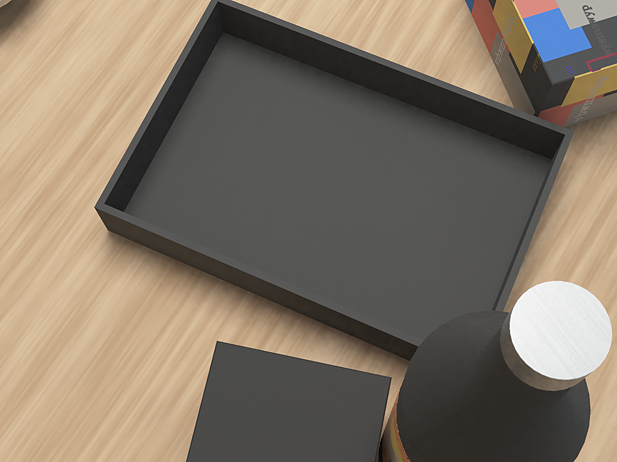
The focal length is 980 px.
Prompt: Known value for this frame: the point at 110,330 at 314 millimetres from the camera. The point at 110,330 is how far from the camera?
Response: 314 millimetres

